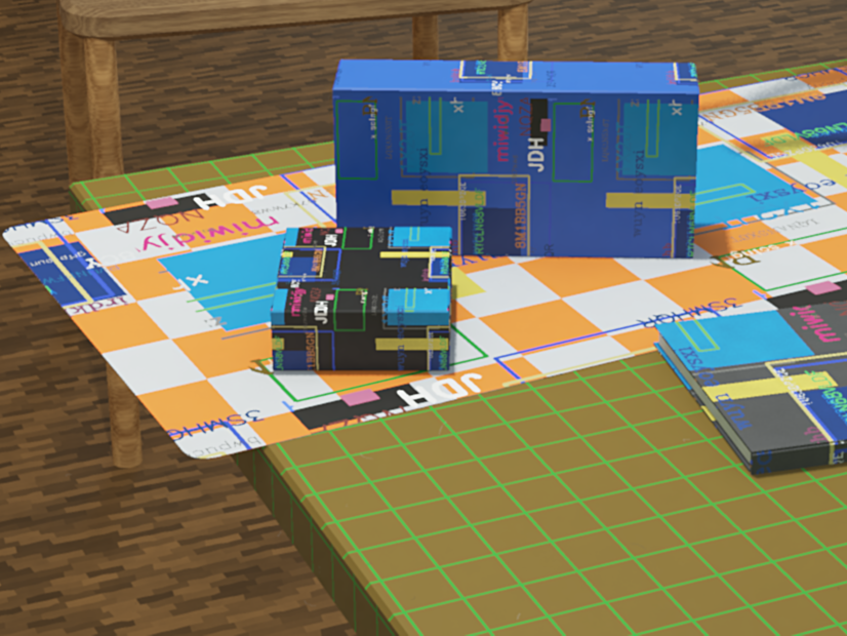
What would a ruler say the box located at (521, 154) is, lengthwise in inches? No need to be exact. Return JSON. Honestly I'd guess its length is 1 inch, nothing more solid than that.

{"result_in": 7}

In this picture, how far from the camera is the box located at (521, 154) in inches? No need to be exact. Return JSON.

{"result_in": 44}

